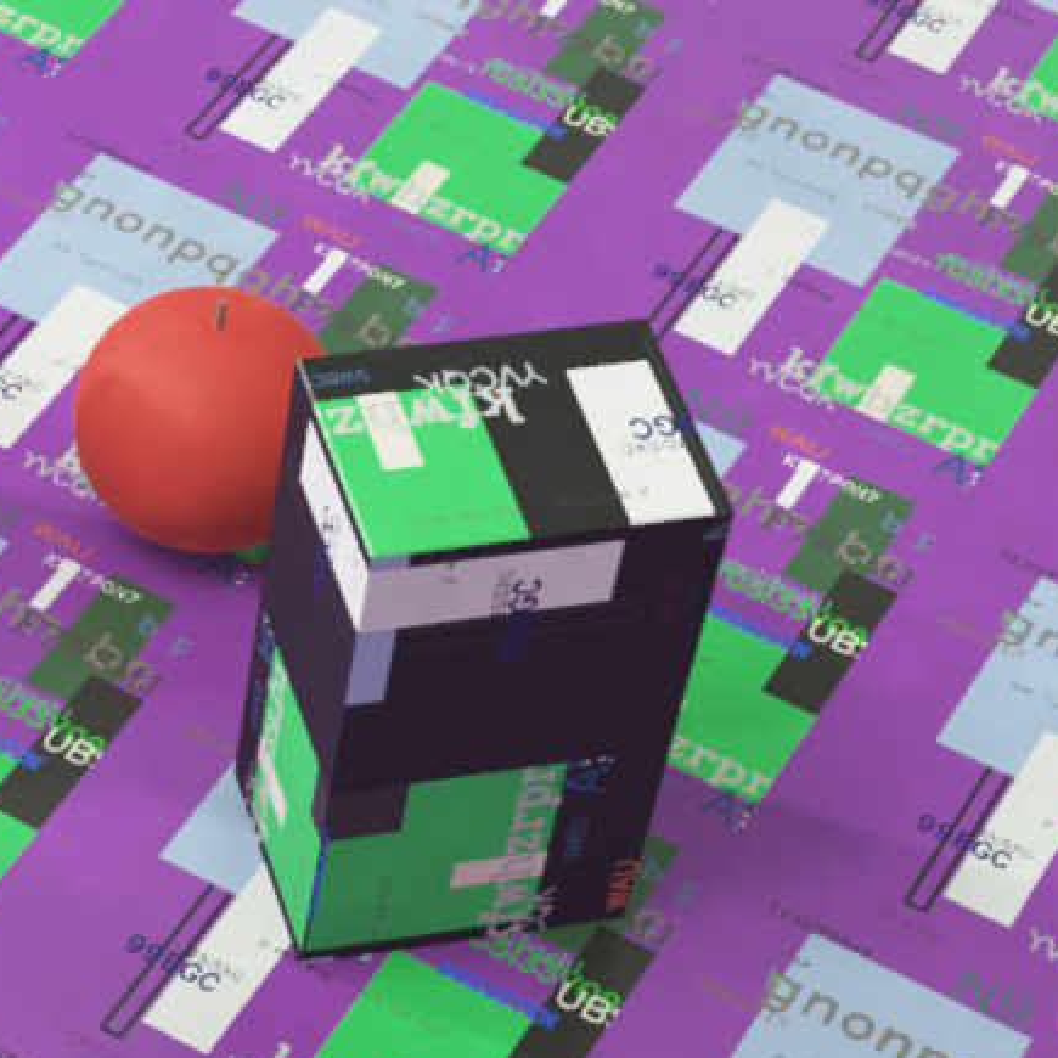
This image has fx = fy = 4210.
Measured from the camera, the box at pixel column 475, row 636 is 108 cm away.
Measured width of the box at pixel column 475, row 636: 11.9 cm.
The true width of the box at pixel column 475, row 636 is 11.9 cm.
